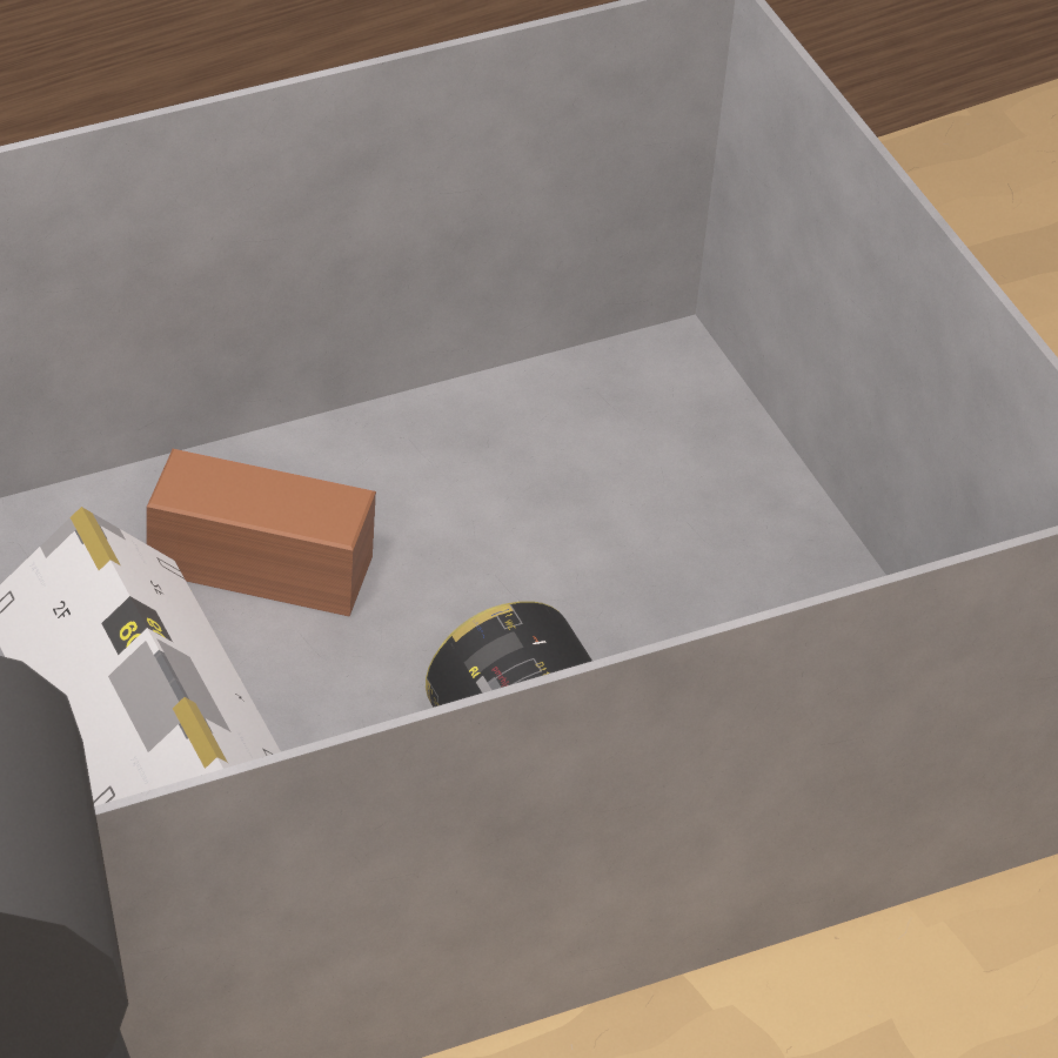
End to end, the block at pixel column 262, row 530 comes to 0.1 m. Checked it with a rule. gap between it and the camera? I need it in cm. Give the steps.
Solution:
Physical span = 10.0 cm (given)
Opposite edges: (147, 508), (372, 556)
Span in the image = sqrt((372 - 147)**2 + (556 - 508)**2) = 230 px
Focal length ~ 3970 px
Distance from the camera = focal length * physical span / span in the image = 3970 * 10.0 / 230 = 172.6 cm
